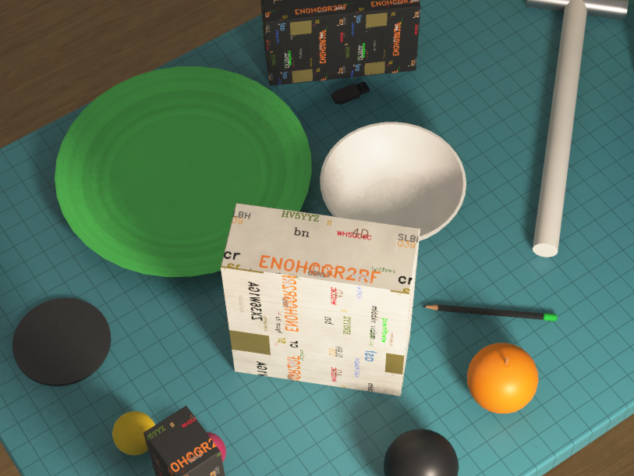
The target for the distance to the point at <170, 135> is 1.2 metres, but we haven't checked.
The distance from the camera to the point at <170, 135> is 1.47 metres.
